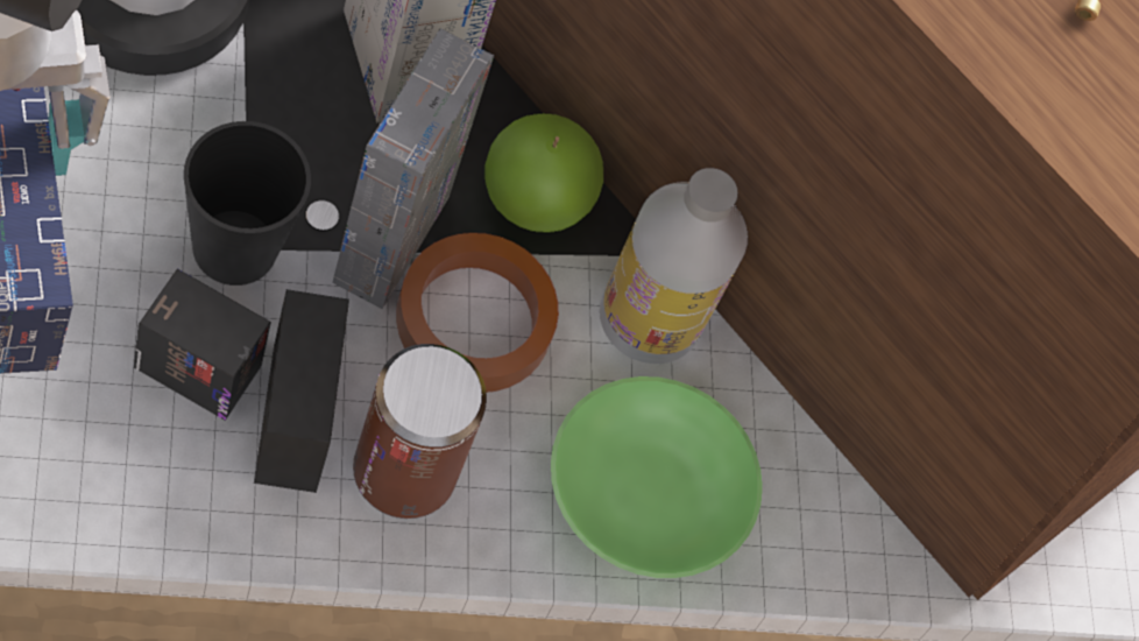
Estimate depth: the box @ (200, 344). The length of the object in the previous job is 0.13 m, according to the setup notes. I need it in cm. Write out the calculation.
Real size ≈ 7.9 cm
Edges: (146, 312), (254, 374)
Apparent size = √((254 - 146)² + (374 - 312)²) = 125 px
Focal length ≈ 2640 px
Distance = focal length × real size / apparent size = 2640 × 7.9 / 125 = 166.8 cm
